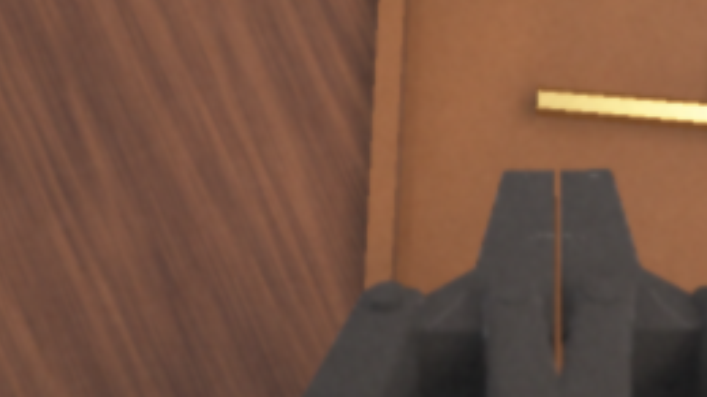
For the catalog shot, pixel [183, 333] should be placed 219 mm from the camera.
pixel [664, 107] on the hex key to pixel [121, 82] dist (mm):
173
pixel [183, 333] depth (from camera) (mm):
275
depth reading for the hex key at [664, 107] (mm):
228
